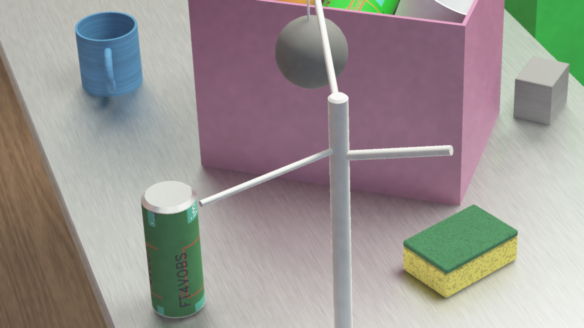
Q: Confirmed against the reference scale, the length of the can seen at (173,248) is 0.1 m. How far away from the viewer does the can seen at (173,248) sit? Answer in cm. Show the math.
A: Real size = 10.0 cm (given)
Opposite edges: (167, 181), (178, 318)
Apparent size = √((178 − 167)² + (318 − 181)²) = 137 px
Focal length ≈ 1560 px
Depth = focal length × real size ÷ apparent size = 1560 × 10.0 ÷ 137 = 113.9 cm
